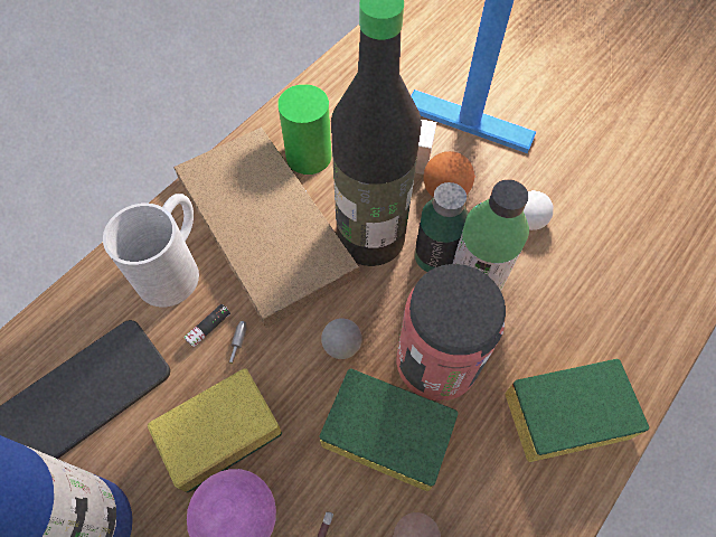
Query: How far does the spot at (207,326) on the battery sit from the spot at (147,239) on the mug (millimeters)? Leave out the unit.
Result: 112
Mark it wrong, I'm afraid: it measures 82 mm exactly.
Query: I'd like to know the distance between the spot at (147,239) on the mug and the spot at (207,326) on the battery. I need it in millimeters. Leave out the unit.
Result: 82
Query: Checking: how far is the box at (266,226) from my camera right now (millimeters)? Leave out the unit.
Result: 466
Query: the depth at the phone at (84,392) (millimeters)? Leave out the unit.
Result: 417
